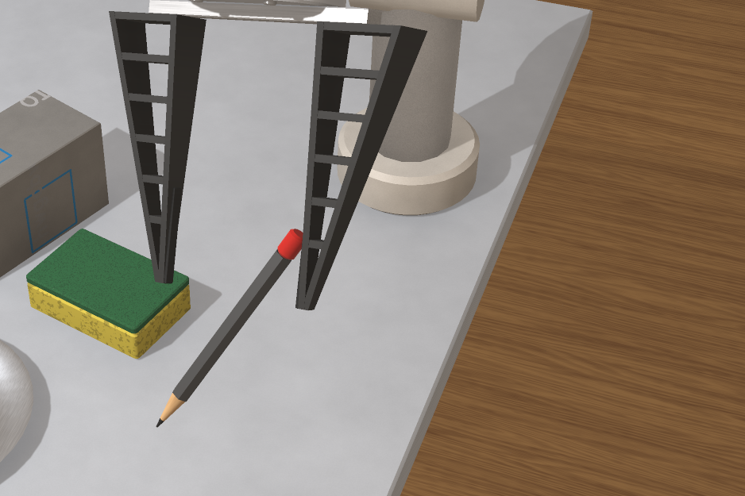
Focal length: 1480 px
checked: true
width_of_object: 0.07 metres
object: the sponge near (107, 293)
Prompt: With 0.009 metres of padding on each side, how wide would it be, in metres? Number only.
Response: 0.088

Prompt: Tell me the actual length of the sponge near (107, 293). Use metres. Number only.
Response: 0.104

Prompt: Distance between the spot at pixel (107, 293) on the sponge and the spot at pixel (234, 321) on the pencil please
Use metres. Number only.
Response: 0.419

